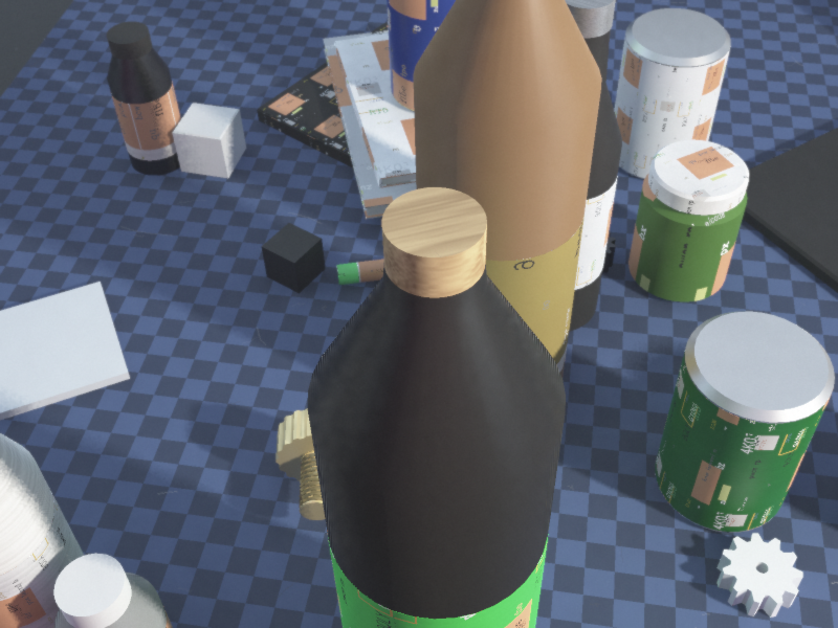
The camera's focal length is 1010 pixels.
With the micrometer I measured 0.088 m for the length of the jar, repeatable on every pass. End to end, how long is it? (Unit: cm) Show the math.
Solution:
Real span ≈ 8.8 cm (as stated)
Answer: 8.8 cm
